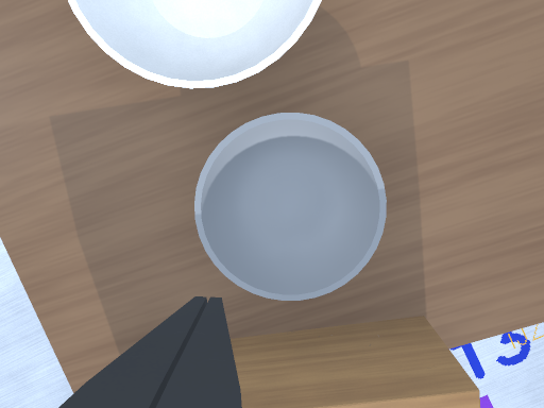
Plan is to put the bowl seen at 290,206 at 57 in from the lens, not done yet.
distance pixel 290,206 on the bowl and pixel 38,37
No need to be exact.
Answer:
6 in
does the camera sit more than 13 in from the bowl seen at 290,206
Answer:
No
